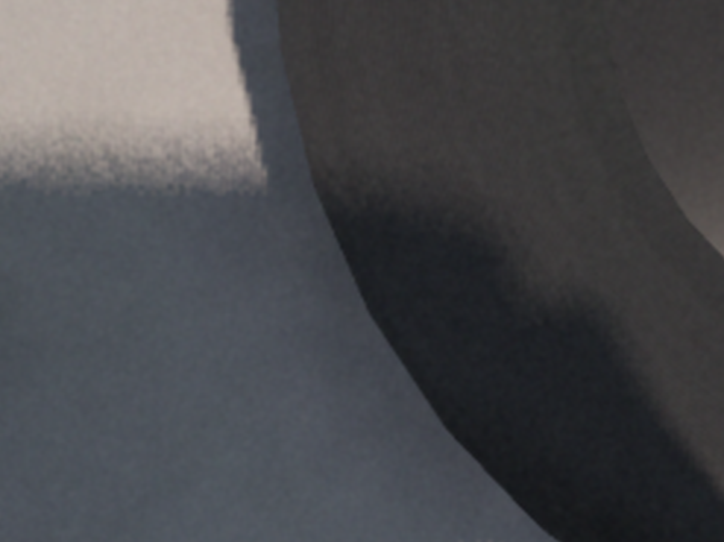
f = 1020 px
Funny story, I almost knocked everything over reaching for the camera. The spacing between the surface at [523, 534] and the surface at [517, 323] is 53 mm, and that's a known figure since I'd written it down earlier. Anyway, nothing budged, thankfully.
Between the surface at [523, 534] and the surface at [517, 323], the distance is 53 mm.
